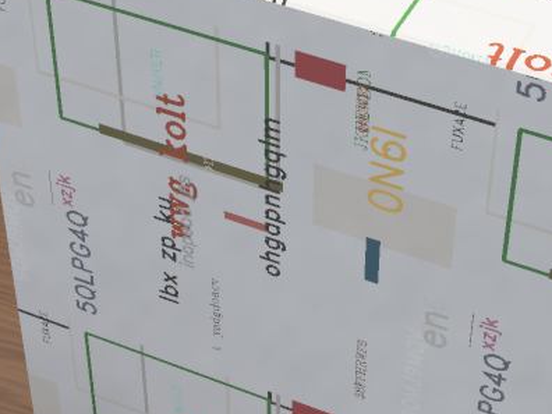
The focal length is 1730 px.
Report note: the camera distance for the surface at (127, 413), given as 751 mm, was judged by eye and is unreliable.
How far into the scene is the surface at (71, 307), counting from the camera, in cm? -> 45.1
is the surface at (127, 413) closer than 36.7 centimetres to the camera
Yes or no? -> no
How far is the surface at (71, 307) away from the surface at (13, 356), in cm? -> 12.1
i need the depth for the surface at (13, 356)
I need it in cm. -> 56.5
